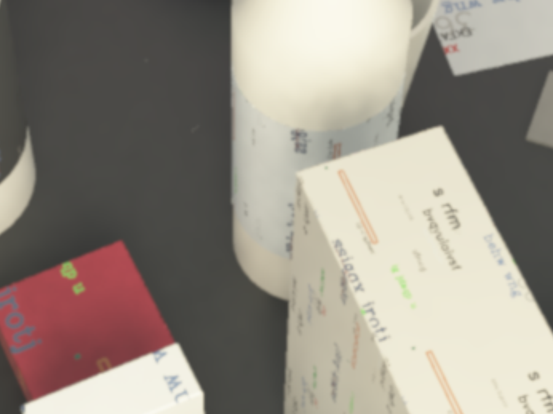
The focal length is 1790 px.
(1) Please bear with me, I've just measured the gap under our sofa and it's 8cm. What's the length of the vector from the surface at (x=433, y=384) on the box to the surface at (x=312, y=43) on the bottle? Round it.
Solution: 17cm.
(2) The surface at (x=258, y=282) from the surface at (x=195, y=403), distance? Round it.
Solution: 13cm.
